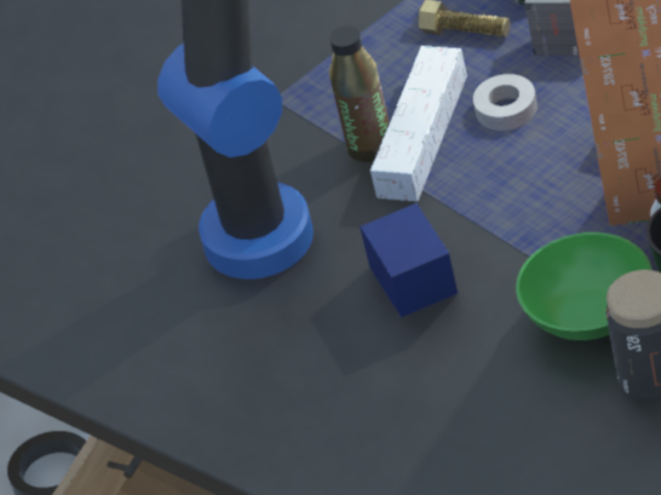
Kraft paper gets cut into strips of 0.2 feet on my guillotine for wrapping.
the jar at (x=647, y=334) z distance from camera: 11.1 feet
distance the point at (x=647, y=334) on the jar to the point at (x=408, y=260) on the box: 0.9 feet
